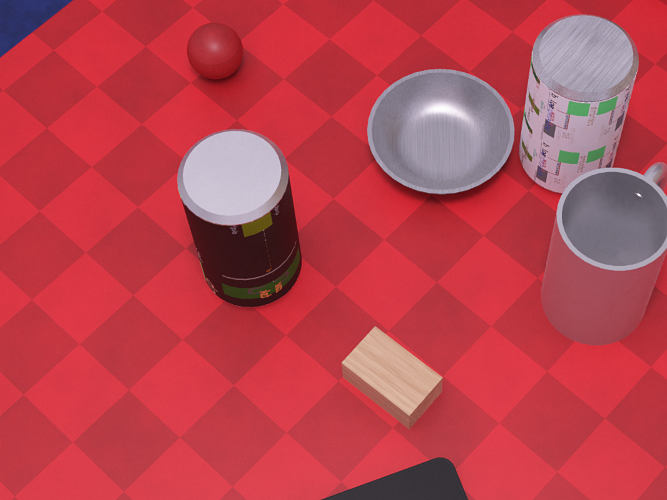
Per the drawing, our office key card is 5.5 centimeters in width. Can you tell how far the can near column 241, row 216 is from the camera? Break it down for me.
Physical size ≈ 6.4 cm
Edge pixels: (191, 233), (293, 202)
Apparent size = sqrt((293 - 191)^2 + (233 - 202)^2) = 107 px
Focal length ≈ 1370 px
Distance from the camera = focal length * physical size / apparent size = 1370 * 6.4 / 107 = 81.9 cm
